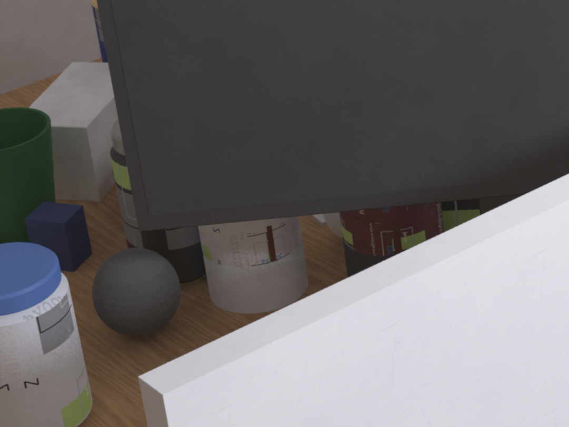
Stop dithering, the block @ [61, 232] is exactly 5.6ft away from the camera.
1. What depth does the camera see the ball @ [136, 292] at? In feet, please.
5.1
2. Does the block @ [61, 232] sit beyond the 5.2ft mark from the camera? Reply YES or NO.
YES
